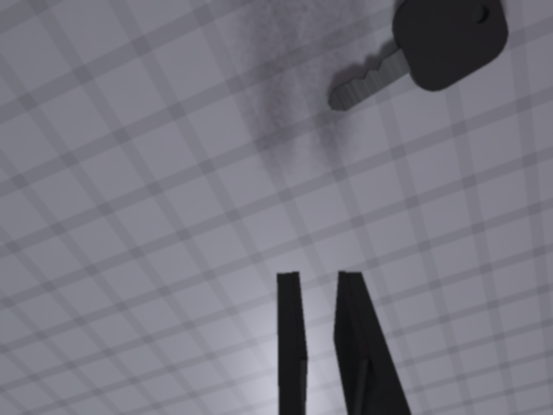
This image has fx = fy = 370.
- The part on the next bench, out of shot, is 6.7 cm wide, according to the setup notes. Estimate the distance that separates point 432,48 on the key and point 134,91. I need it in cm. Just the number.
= 7.5
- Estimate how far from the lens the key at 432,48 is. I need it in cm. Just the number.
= 8.9
